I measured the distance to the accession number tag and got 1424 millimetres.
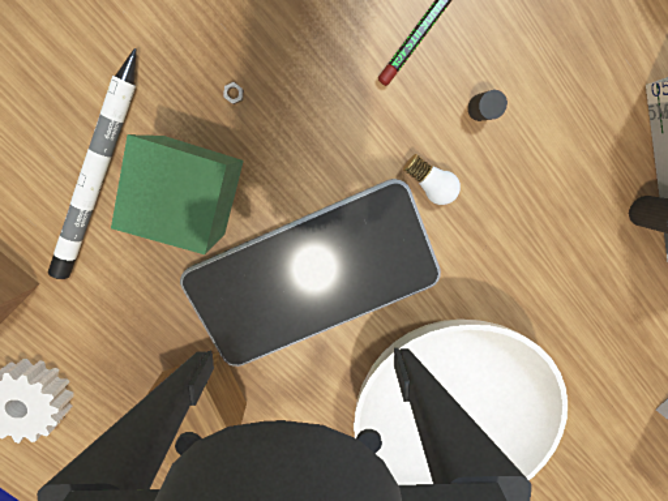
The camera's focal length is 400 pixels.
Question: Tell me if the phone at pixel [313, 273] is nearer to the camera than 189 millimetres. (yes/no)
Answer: No

